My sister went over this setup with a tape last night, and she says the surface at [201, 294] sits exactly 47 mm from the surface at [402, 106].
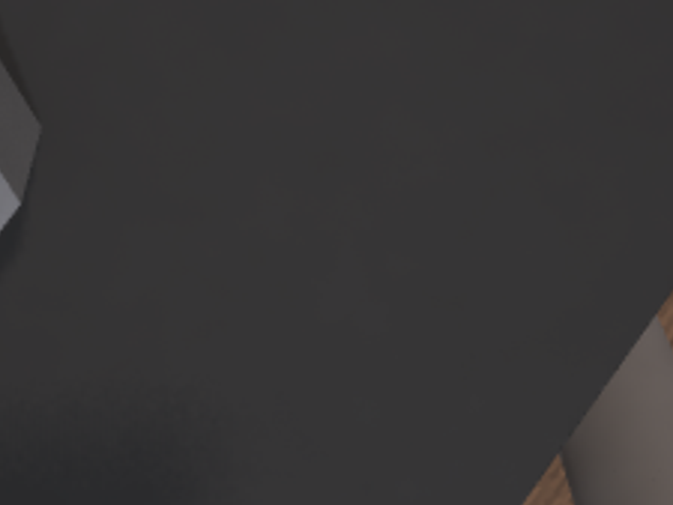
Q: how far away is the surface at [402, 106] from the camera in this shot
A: Depth: 171 mm.
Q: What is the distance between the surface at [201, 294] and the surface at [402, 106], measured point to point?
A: 47 mm
